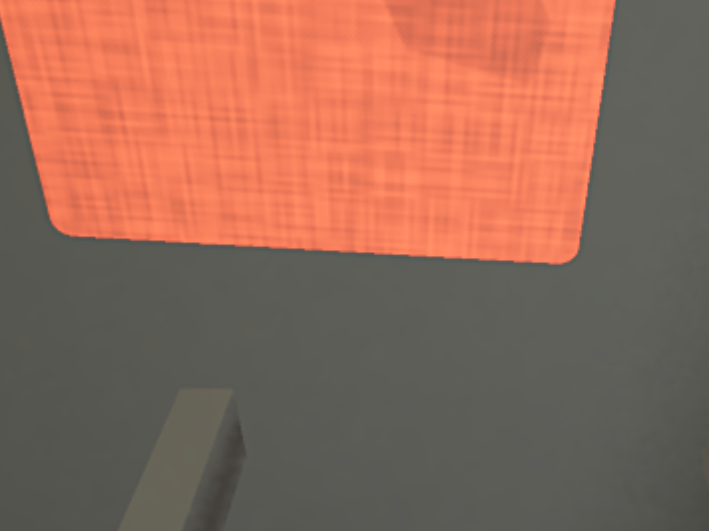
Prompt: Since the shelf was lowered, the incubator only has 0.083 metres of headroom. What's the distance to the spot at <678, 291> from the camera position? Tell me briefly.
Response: Estimated at 0.458 metres.

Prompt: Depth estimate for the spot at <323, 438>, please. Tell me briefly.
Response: Its depth is about 0.558 metres.

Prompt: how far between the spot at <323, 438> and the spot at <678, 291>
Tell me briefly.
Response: It's about 0.247 metres.

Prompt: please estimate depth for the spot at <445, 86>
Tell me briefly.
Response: It's about 0.41 metres away.

